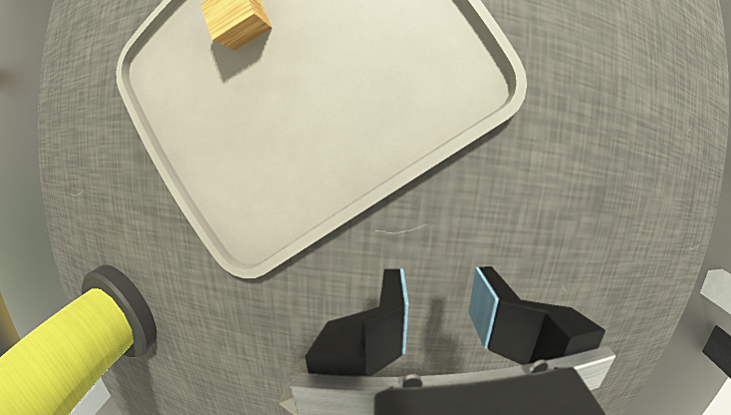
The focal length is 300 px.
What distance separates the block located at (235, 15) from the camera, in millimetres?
119 millimetres
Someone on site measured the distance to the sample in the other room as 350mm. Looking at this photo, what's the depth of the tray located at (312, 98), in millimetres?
152 millimetres
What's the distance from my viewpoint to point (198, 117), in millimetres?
159 millimetres
